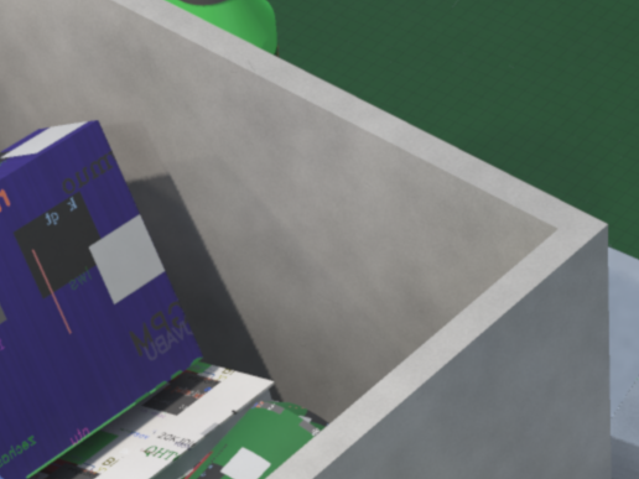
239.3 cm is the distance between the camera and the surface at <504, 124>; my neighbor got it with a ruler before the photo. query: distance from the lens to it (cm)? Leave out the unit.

239.3

